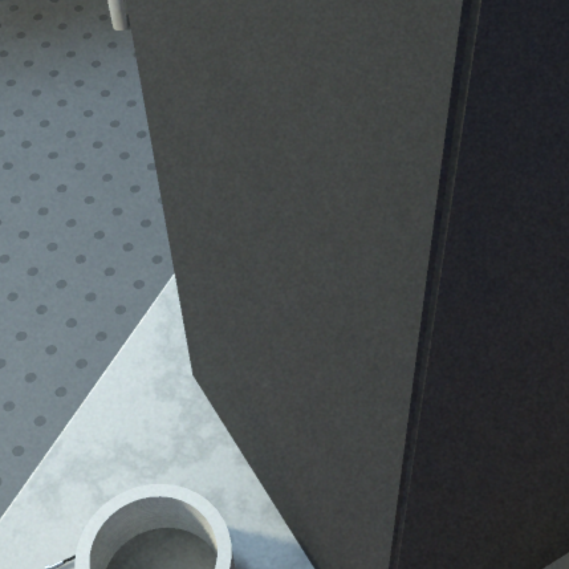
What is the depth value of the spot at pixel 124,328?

Around 72.3 inches.

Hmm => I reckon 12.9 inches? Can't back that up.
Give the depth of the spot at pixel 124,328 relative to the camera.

Around 72.3 inches.

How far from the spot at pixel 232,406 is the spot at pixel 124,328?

Around 43.9 inches.

